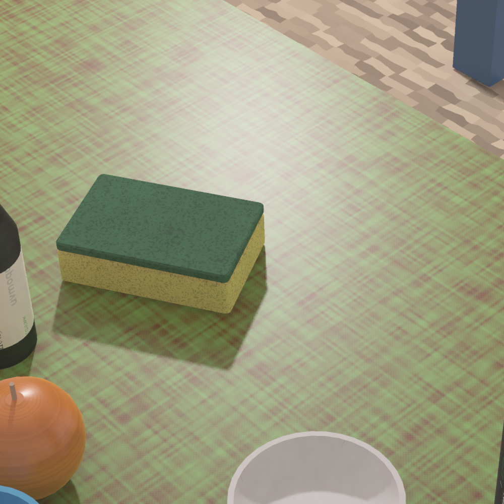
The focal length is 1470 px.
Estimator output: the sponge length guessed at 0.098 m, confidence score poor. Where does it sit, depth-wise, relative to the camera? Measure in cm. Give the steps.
True size ≈ 11.0 cm
Opposite edges: (68, 223), (255, 260)
Size in the image = √((255 − 68)² + (260 − 223)²) = 191 px
Distance = focal length × true size / size in the image = 1470 × 11.0 / 191 = 84.7 cm
